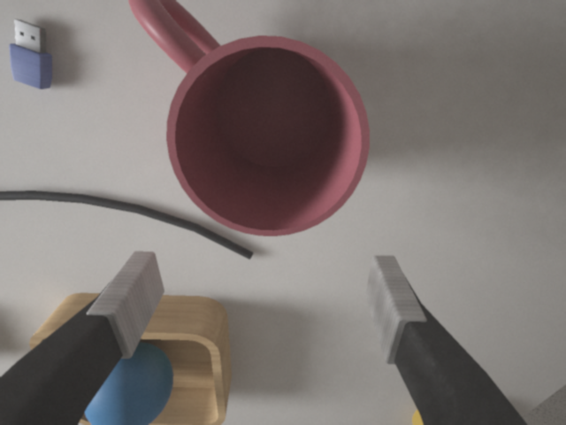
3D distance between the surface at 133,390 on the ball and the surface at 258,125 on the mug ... 0.212m
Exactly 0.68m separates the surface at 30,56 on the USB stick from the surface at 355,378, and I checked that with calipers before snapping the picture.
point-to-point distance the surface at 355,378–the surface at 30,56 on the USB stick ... 0.68m
